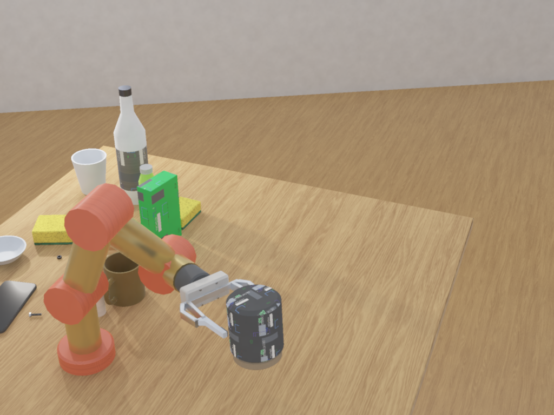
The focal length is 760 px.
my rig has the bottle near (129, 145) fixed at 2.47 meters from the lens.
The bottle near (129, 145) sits 2.47 meters from the camera.
